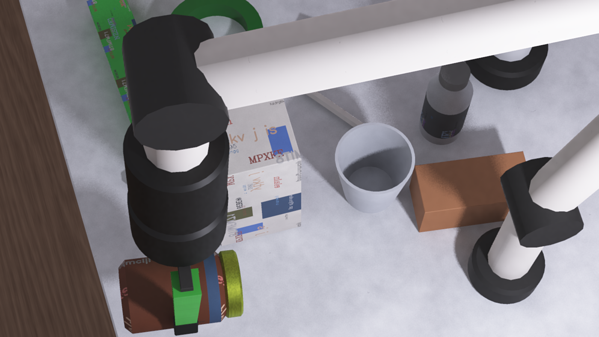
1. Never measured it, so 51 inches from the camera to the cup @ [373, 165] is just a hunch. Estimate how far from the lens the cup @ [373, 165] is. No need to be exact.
41 inches
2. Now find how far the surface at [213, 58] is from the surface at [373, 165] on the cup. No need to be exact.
20 inches
